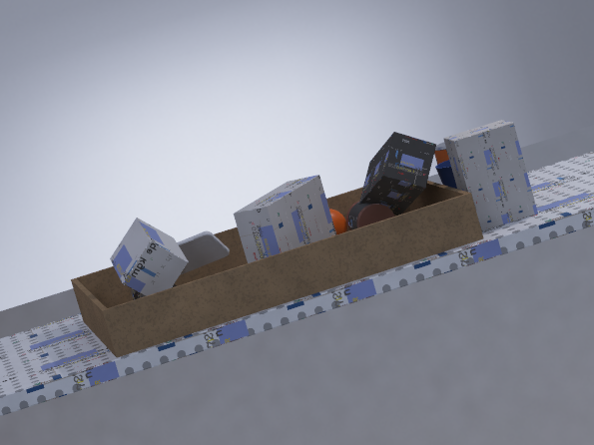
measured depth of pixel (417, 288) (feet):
21.4
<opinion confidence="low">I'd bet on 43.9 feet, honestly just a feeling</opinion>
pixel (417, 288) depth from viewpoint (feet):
21.4
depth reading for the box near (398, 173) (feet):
12.1
